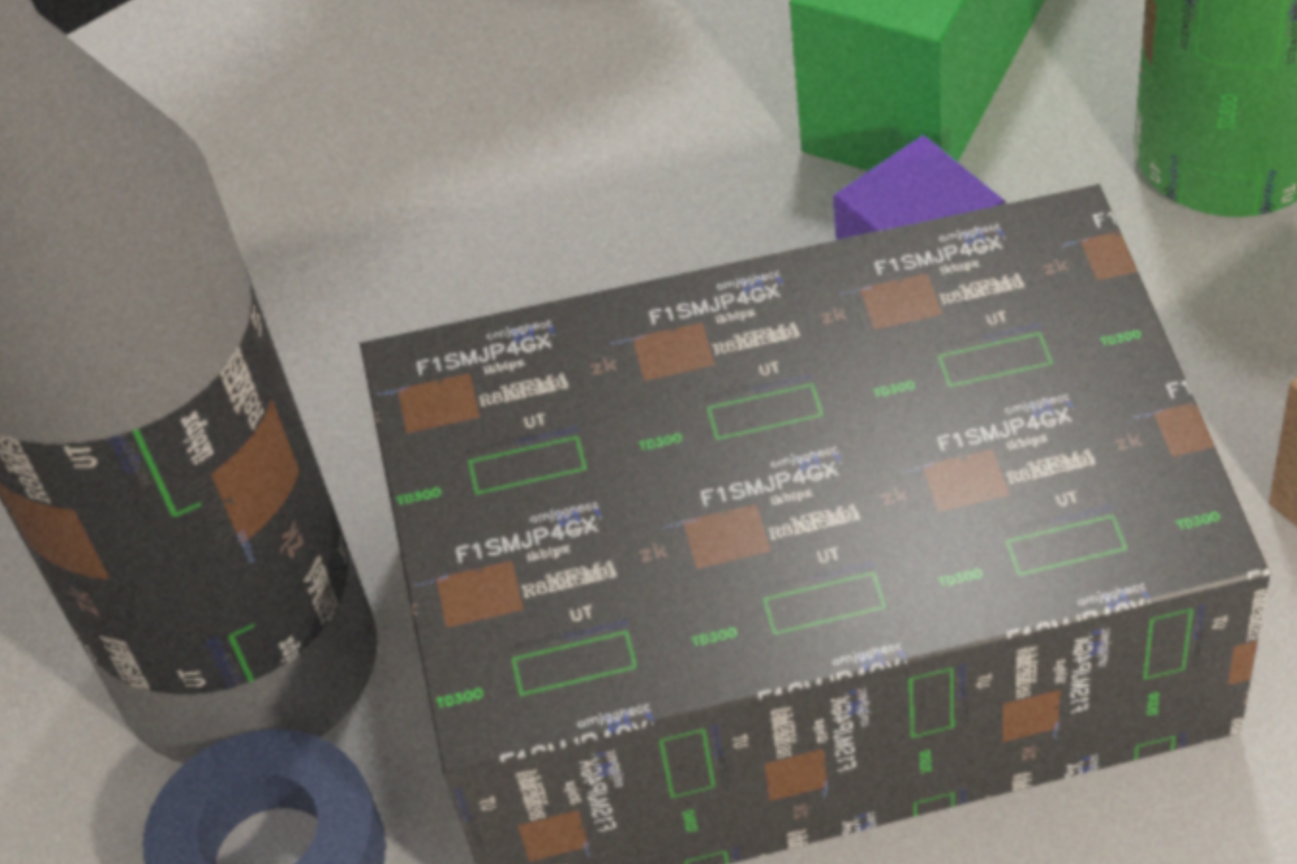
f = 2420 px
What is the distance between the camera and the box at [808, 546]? ~62.4 centimetres
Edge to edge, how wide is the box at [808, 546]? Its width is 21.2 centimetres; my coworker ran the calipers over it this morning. 21.2 centimetres
